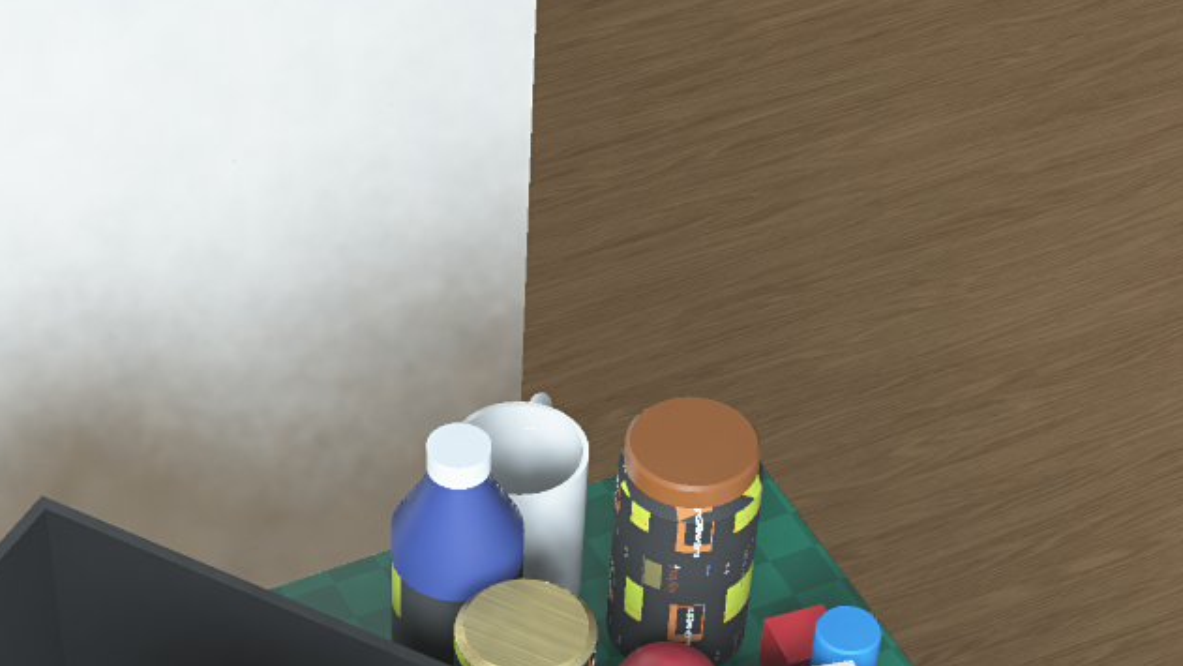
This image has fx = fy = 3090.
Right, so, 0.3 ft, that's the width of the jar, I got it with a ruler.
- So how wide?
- 0.3 ft
